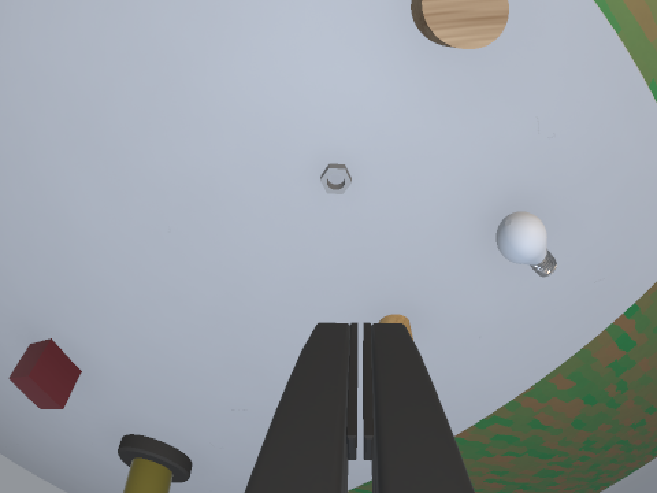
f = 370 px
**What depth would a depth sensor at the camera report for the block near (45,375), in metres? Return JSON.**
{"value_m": 0.237}

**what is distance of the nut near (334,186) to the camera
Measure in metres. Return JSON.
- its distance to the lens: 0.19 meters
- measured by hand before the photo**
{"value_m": 0.19}

